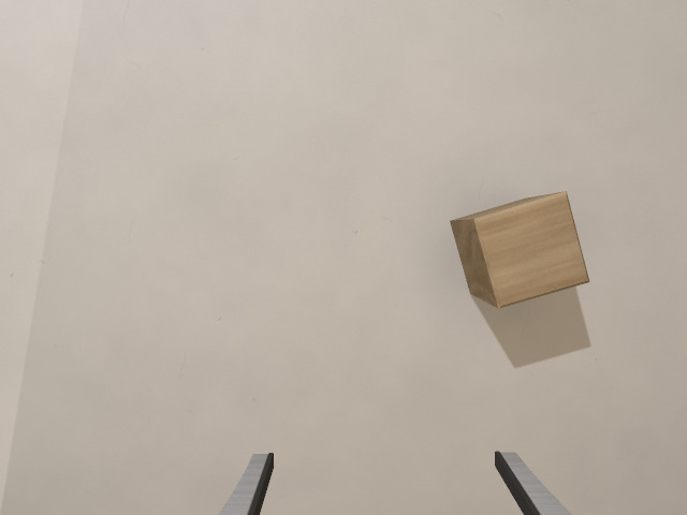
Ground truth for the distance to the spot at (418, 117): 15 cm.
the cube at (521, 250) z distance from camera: 12 cm
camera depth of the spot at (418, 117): 15 cm
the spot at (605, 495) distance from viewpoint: 16 cm
